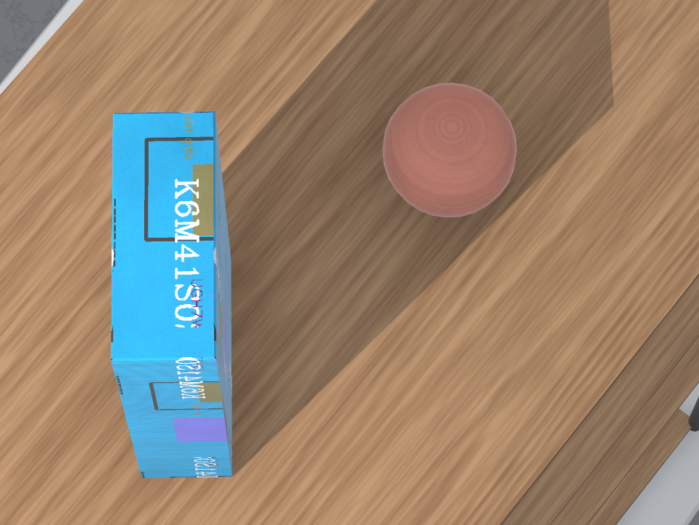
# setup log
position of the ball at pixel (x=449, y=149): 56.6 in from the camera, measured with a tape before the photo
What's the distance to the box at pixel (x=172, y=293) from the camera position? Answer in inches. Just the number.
49.5
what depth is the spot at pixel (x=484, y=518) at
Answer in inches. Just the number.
57
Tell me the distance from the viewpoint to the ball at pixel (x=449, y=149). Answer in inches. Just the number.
56.6
